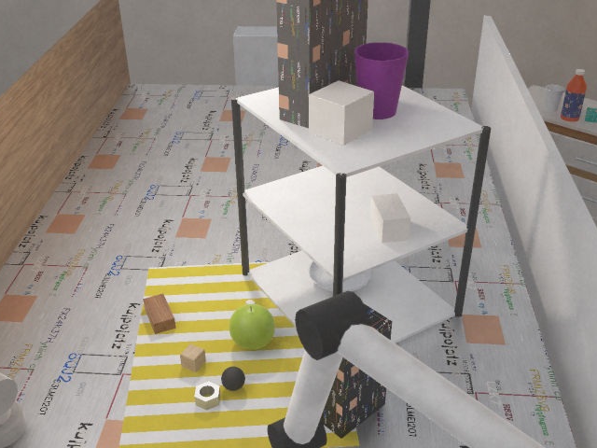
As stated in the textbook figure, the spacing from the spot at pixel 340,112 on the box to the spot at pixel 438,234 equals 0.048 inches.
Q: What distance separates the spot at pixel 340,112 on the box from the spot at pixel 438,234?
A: That 0.048 inches doesn't fit this picture. I'd estimate 11.8 inches.
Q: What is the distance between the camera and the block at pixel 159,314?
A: 51.3 inches
